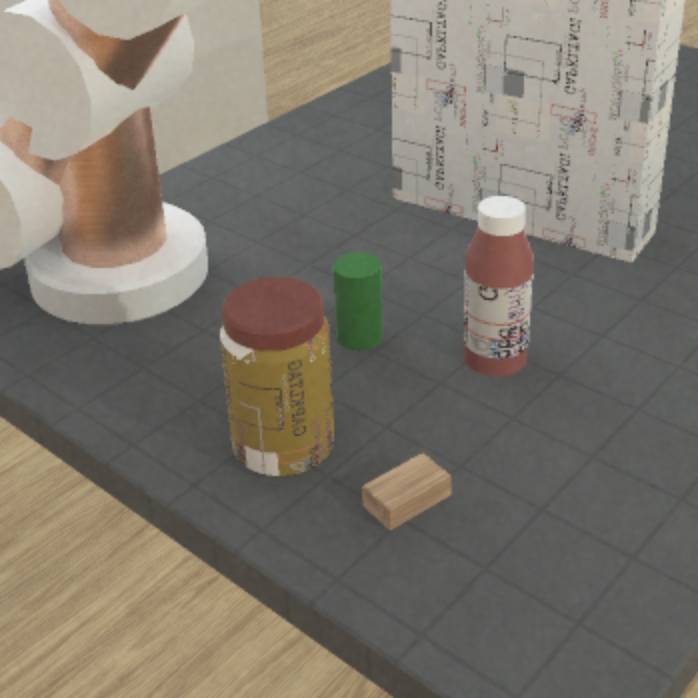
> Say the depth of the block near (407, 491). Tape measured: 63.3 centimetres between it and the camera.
According to the information above, 63.3 centimetres.
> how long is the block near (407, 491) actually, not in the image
It's 4.9 centimetres long.
